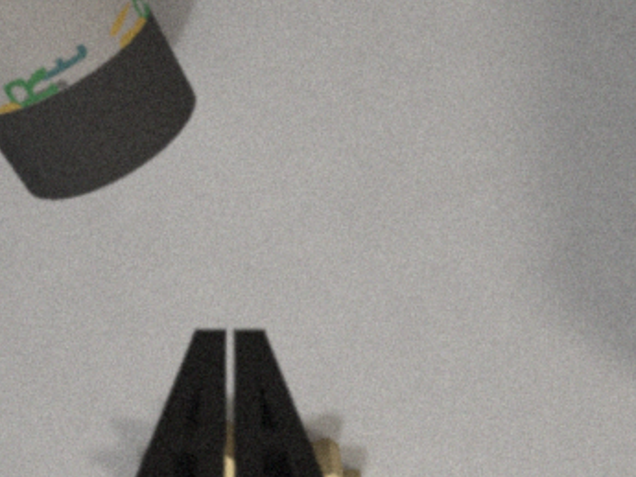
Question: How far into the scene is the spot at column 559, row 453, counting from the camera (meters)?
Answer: 0.227 m

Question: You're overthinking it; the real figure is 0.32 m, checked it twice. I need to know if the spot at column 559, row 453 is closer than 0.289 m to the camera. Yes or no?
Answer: no

